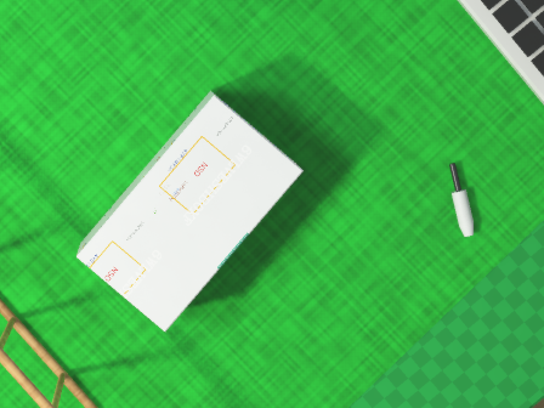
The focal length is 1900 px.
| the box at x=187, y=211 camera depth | 44.2 in. |
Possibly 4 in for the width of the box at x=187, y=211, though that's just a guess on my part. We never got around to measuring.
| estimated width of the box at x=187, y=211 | 2.8 in. |
